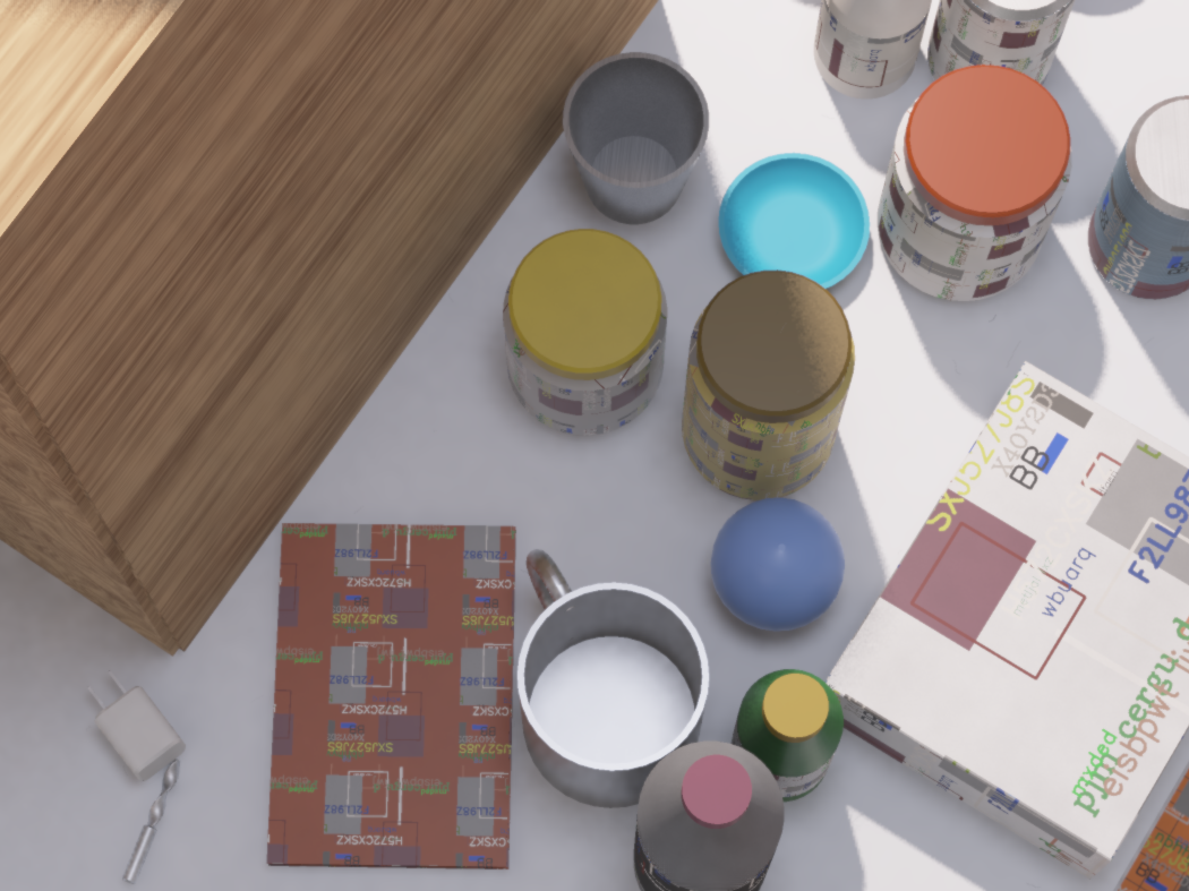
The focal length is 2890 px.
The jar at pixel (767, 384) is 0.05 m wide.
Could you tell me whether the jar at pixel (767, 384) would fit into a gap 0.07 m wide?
yes
